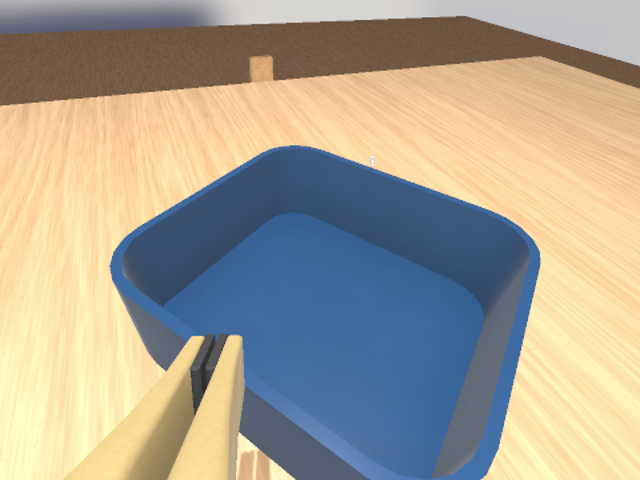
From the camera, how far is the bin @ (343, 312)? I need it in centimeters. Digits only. 23.8
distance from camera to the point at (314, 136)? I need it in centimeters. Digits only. 43.8
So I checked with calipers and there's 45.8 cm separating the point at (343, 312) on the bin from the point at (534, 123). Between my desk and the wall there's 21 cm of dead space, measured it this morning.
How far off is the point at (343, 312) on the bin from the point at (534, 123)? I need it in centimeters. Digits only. 45.8
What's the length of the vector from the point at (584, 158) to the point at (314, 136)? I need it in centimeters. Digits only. 33.4
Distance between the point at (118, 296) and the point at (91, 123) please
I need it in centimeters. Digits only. 30.5
